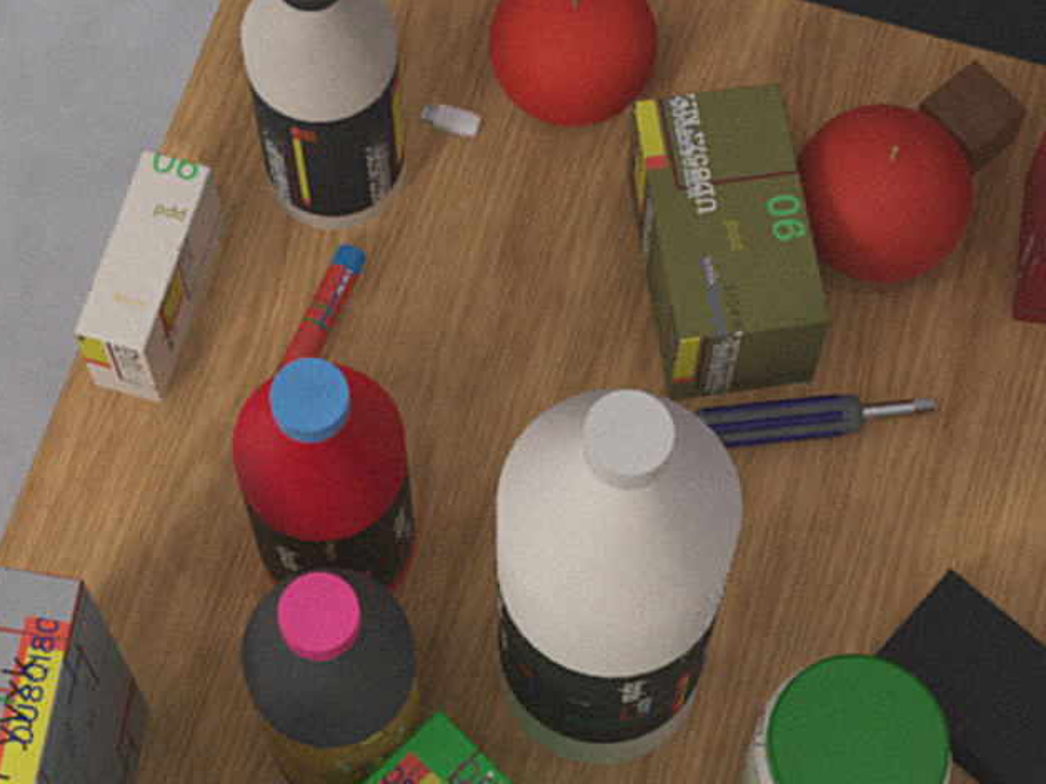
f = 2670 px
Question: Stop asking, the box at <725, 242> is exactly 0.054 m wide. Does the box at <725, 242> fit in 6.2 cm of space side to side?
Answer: yes

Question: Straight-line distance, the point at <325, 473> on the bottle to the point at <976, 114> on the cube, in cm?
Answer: It comes to 27.6 cm.

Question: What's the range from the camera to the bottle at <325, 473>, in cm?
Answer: That's 75.7 cm.

